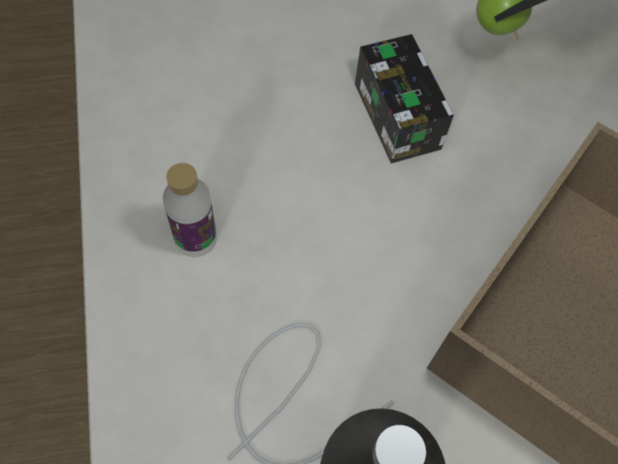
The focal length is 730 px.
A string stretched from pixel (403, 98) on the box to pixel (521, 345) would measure 30.9 cm.
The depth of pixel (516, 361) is 78.6 cm.
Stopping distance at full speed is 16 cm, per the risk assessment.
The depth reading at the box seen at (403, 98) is 85.2 cm.
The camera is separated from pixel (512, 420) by 73.9 cm.
